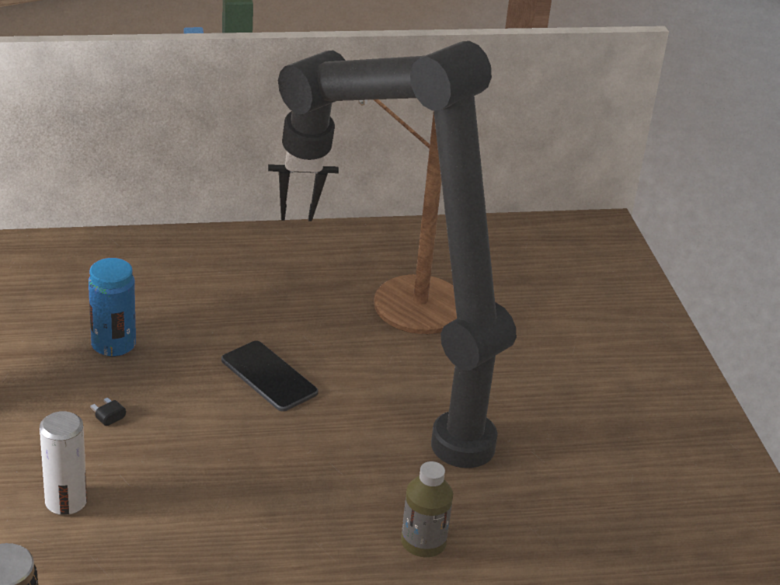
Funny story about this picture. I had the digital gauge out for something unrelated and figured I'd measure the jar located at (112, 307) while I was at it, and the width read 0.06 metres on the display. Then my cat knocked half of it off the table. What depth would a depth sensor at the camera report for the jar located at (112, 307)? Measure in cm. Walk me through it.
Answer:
Real size = 6.0 cm (as stated)
Opposite edges: (90, 307), (135, 306)
Size in pixels = sqrt((135 - 90)**2 + (307 - 306)**2) = 45 px
Focal length ~ 1460 px
Distance from the camera = focal length * real size / size in pixels = 1460 * 6.0 / 45 = 194.7 cm
